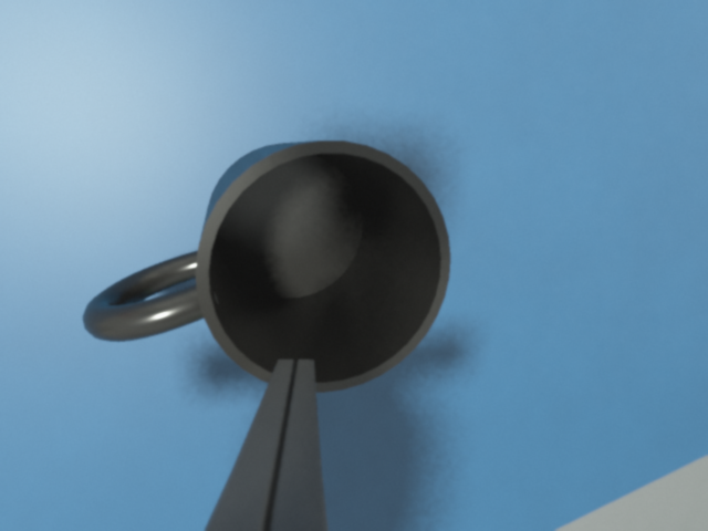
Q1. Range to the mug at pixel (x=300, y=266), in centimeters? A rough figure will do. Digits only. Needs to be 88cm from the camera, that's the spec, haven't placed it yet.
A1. 19

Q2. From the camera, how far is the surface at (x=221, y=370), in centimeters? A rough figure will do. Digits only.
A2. 20

